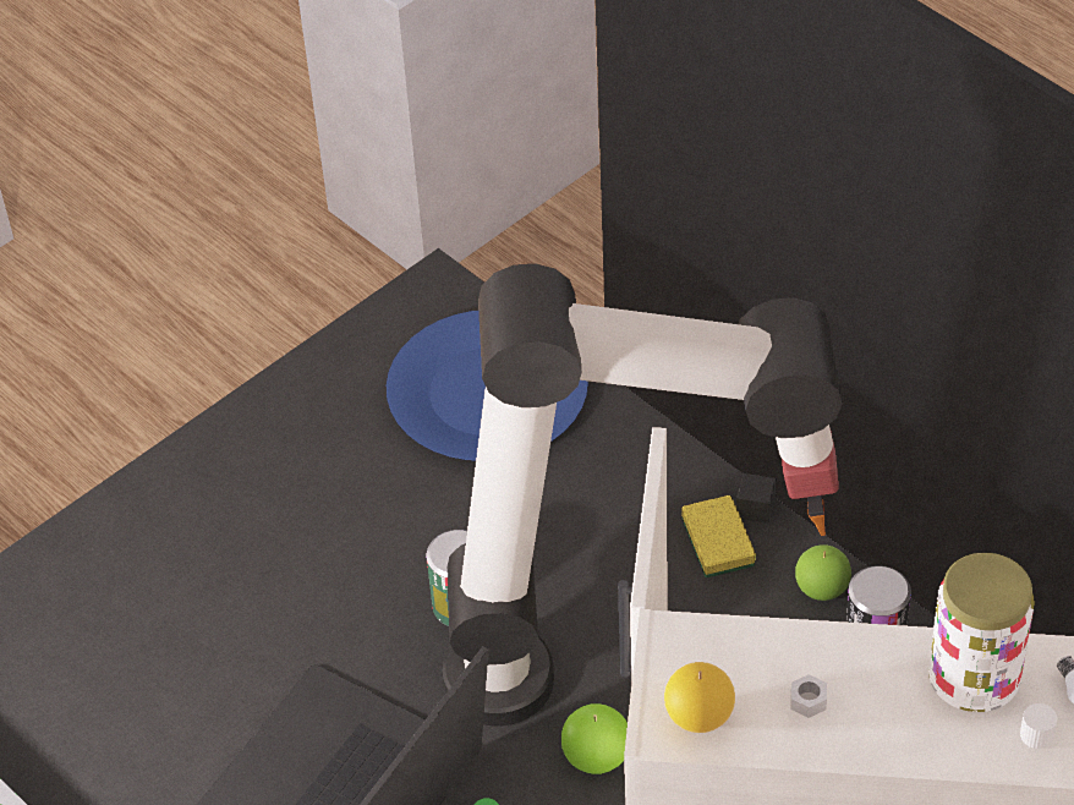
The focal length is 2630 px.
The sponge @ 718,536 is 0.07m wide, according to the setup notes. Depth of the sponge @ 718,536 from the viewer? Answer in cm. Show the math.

Real size: about 7.0 cm (as stated)
Edges: (692, 546), (742, 526)
Size in pixels = sqrt((742 - 692)^2 + (546 - 526)^2) = 54 px
Depth = focal length * real size / size in pixels = 2630 * 7.0 / 54 = 340.9 cm
